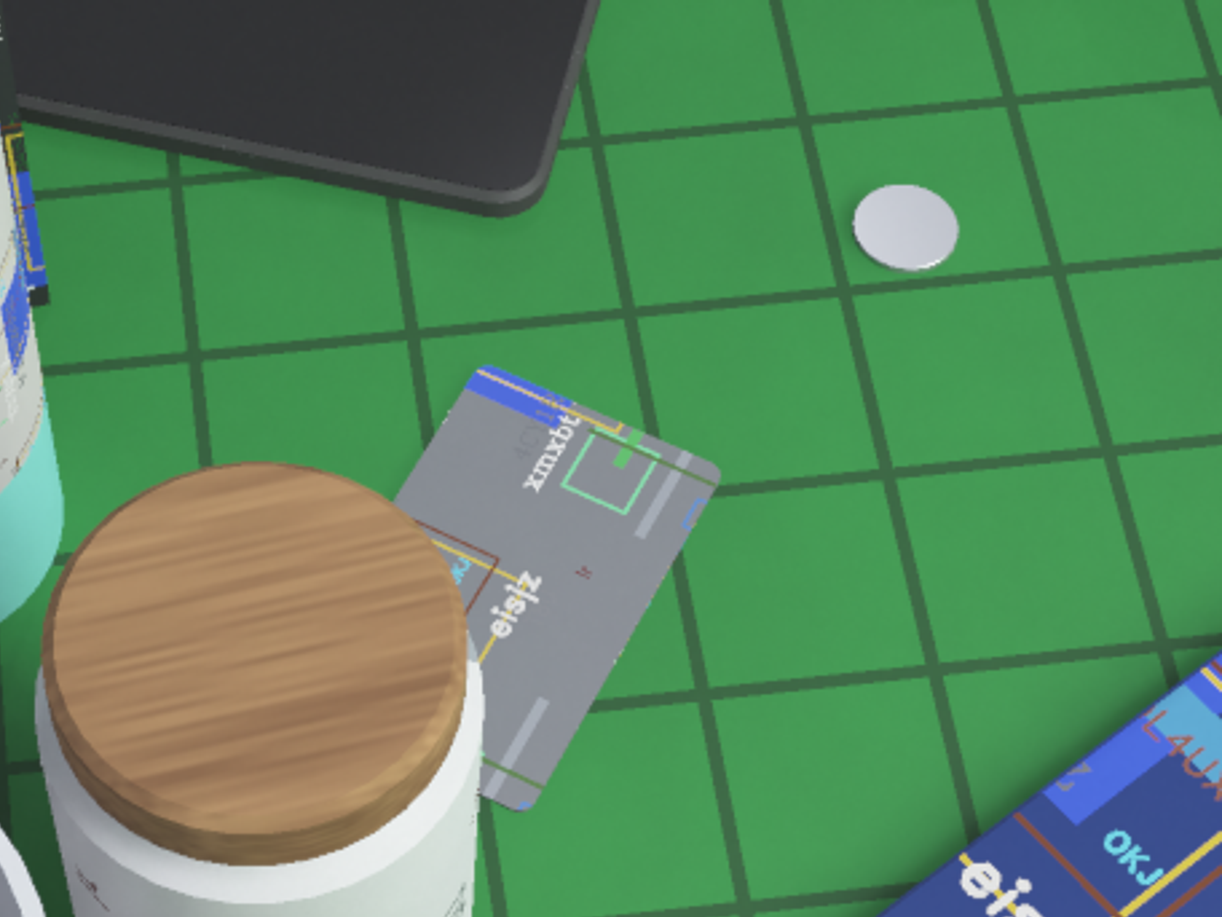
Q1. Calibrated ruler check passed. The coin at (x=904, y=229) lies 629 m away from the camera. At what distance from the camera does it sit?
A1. It looks closer to 629 millimetres, so I'd double-check that 629 m.

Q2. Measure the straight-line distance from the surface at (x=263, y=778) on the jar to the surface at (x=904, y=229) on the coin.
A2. 246 millimetres

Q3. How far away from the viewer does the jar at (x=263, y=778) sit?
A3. 445 millimetres

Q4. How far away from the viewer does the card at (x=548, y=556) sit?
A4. 592 millimetres

